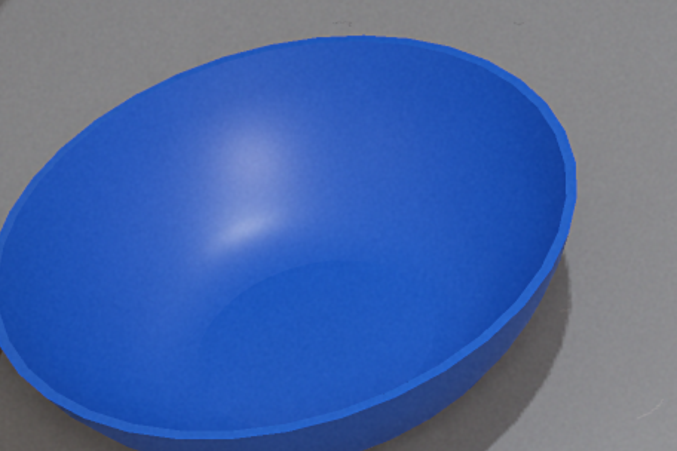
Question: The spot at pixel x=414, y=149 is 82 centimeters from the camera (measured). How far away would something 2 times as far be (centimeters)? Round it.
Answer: 164 centimeters.

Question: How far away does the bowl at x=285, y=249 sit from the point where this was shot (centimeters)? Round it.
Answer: About 83 centimeters.

